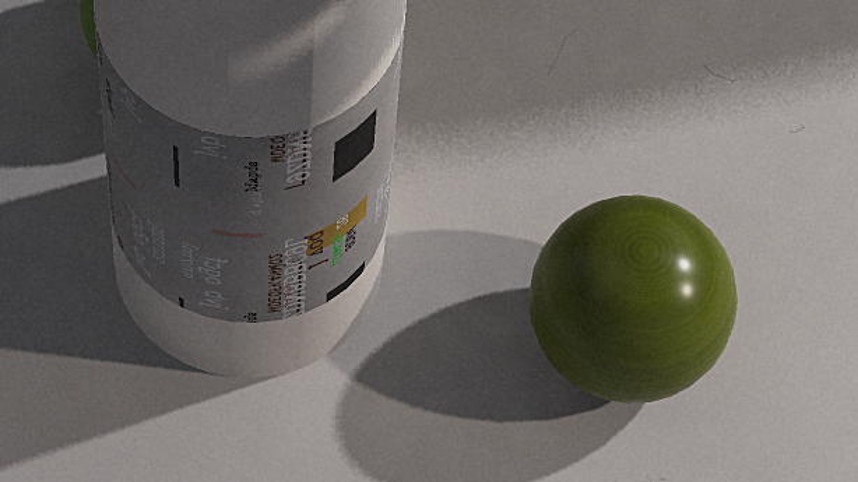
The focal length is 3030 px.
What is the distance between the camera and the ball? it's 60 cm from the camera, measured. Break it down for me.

Distance ≈ 60.0 cm (from the question)
There's nothing to calculate: the depth is 60.0 cm.
